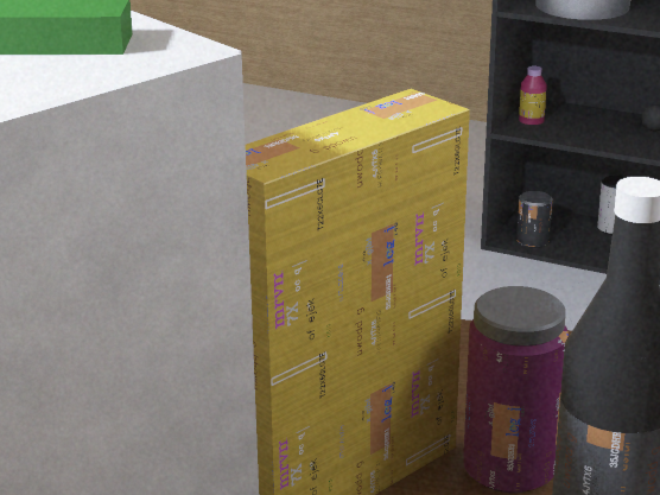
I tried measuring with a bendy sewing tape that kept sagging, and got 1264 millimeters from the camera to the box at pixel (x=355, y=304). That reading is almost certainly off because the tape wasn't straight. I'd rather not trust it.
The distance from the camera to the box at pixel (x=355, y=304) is 928 millimeters.
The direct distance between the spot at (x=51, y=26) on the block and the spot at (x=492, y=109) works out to 2188 millimeters.
